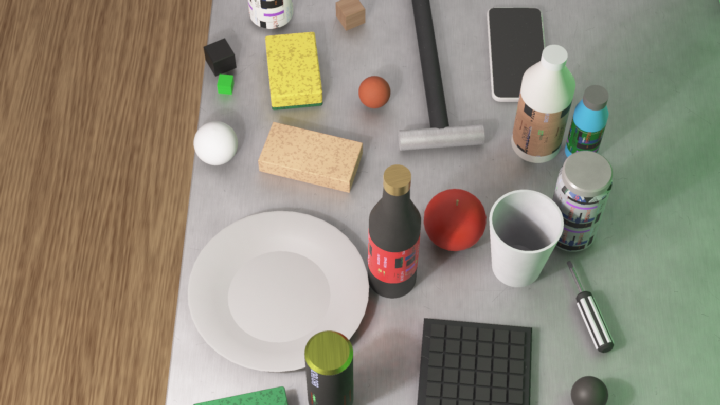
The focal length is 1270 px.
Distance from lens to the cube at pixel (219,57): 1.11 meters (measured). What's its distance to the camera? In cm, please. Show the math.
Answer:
Distance = 111.0 cm (as stated)
So the depth is 111.0 cm.
